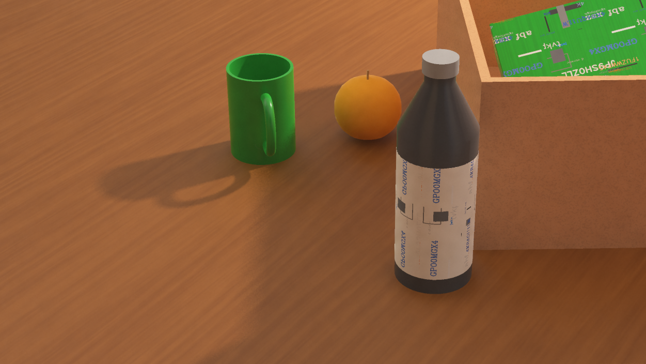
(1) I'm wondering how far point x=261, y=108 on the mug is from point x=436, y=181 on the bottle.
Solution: 28.4 cm
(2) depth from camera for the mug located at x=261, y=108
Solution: 121.3 cm
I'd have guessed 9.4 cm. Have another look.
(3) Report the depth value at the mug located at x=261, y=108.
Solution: 121.3 cm
